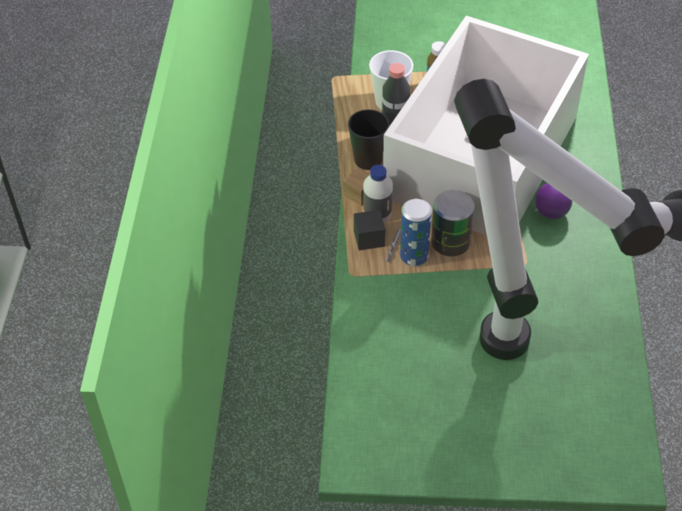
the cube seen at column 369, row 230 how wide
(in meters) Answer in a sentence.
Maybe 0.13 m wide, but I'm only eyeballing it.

The cube seen at column 369, row 230 measures 0.06 meters across.

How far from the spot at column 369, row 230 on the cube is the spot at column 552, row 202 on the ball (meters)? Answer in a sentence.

From the spot at column 552, row 202 on the ball to the spot at column 369, row 230 on the cube it is 0.35 meters.

